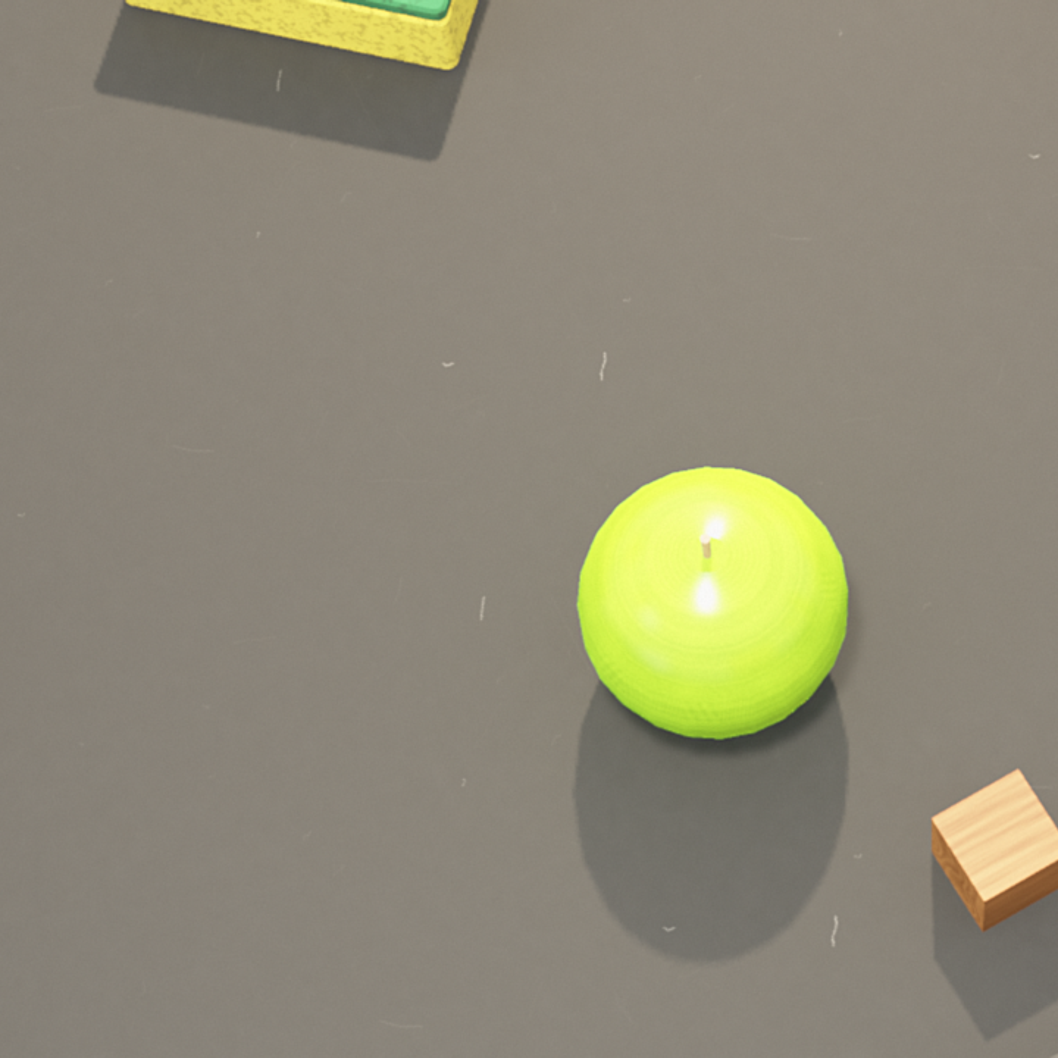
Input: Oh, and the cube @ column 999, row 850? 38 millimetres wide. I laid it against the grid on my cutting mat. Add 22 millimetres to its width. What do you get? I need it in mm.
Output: Going by the figure you gave, it's 60 millimetres.
